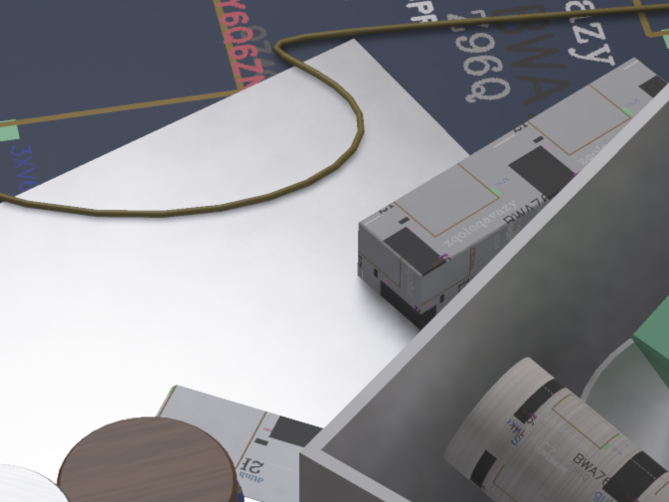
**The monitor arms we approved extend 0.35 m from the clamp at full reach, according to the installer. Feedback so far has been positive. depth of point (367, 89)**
2.14 m

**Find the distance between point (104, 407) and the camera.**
1.99 m

